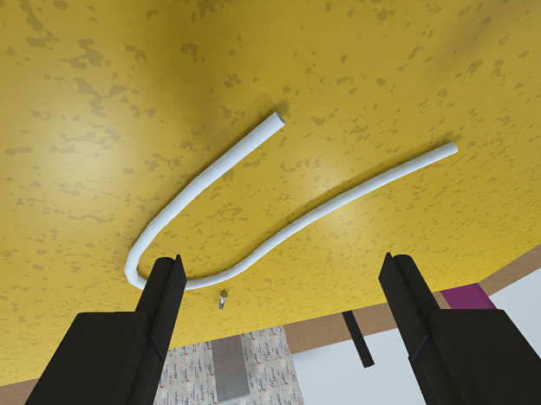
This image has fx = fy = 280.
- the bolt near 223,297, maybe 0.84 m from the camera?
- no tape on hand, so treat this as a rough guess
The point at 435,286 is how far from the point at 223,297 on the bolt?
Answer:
0.32 m
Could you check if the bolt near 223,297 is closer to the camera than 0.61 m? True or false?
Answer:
true
